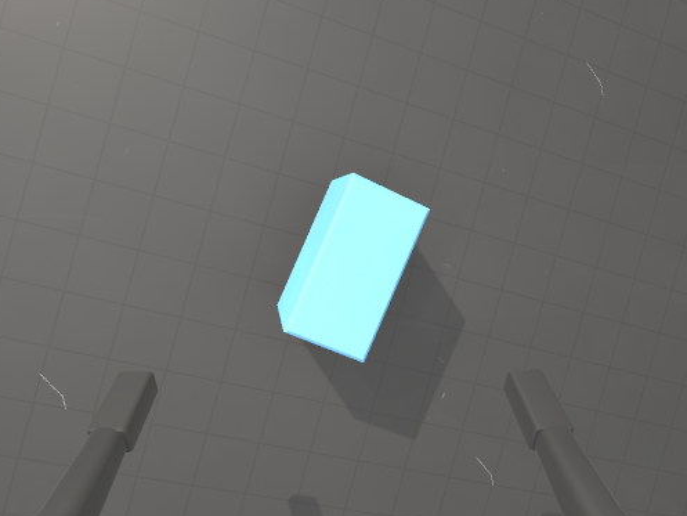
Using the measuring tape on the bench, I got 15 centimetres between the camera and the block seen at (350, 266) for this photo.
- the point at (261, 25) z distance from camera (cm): 17.7
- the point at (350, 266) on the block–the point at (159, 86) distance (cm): 10.7
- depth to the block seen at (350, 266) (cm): 15
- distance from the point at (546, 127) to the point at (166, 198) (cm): 17.5
